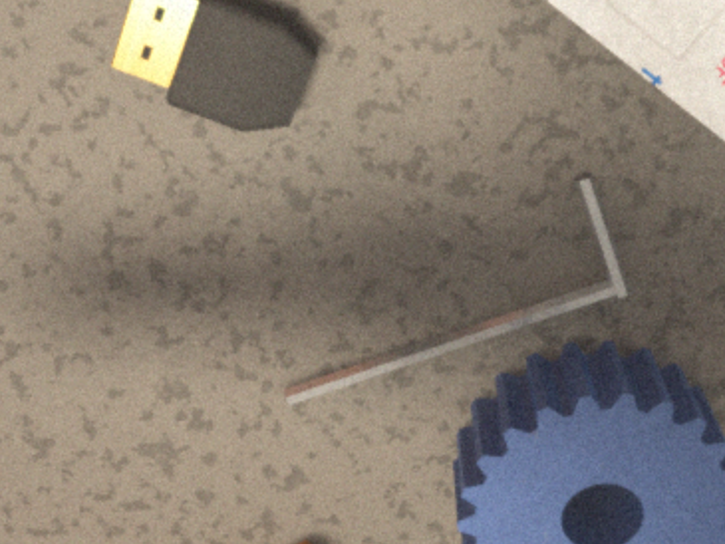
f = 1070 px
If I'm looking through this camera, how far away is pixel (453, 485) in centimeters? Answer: 20.1 centimeters
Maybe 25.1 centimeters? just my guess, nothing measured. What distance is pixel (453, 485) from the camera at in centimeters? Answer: 20.1 centimeters
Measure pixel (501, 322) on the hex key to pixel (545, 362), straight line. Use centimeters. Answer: 1.2 centimeters
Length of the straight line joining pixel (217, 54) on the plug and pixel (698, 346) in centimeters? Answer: 9.7 centimeters
